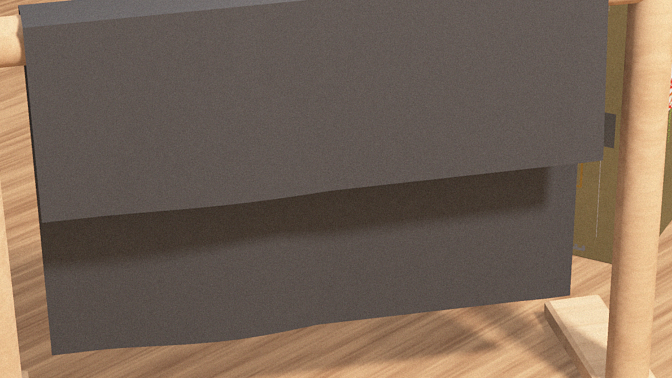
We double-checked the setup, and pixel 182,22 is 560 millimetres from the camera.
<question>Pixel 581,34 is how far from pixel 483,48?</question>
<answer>Approx. 32 millimetres.</answer>
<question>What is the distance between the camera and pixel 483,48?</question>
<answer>Approx. 585 millimetres.</answer>
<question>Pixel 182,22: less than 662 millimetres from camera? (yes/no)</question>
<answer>Yes.</answer>
